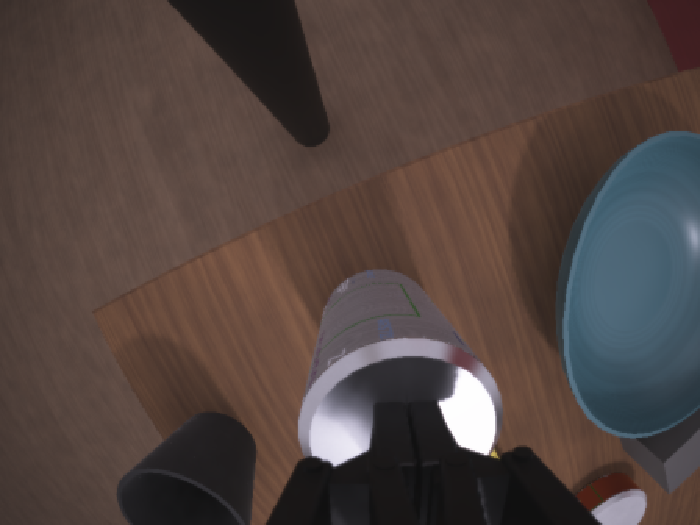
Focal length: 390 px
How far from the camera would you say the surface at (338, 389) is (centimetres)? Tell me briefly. Looks like 10.5 cm.
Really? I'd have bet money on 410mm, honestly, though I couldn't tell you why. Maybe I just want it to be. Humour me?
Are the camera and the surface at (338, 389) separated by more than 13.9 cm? No.
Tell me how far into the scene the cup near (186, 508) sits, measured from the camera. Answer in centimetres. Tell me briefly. About 20.4 cm from the camera.
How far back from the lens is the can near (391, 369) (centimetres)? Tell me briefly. Somewhere near 10.4 cm.
